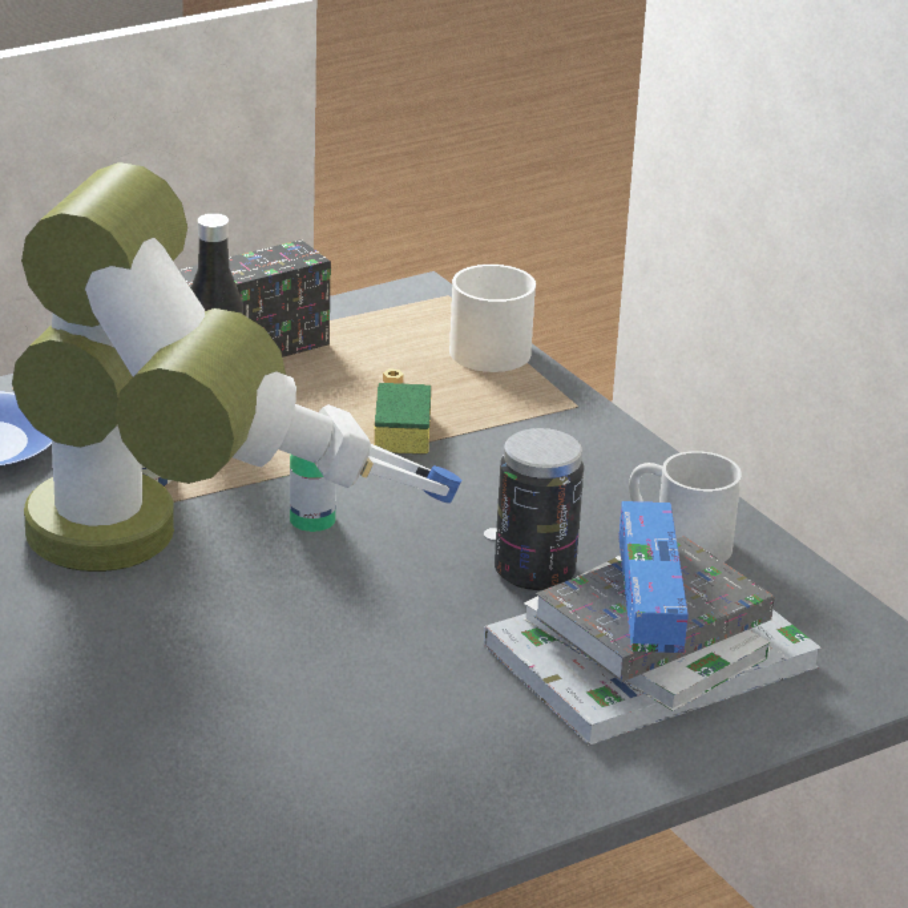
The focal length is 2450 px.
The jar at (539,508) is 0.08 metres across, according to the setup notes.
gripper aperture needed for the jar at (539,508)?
0.08 metres
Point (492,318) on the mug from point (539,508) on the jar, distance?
~0.46 metres
